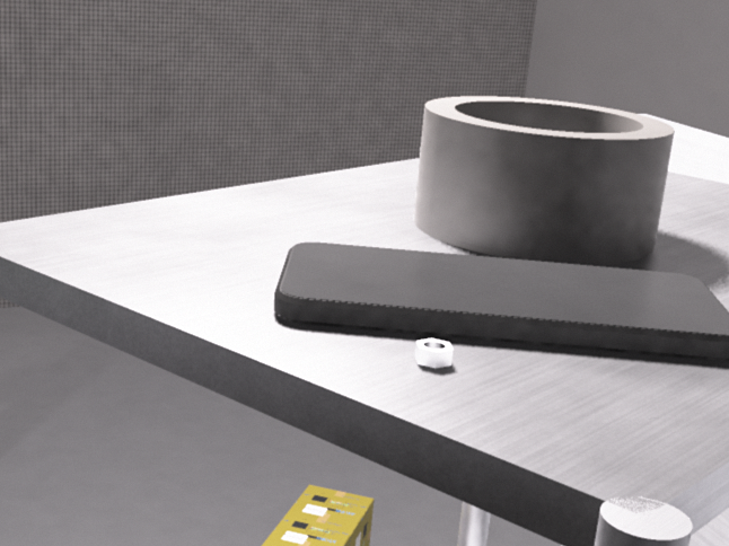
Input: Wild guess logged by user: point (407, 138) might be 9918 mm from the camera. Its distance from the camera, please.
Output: 4778 mm.
